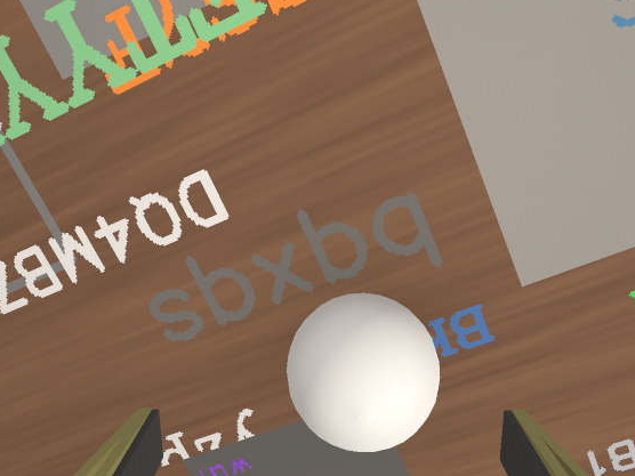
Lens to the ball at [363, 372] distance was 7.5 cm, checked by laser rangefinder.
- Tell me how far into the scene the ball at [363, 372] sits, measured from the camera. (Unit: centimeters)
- 7.5 cm.
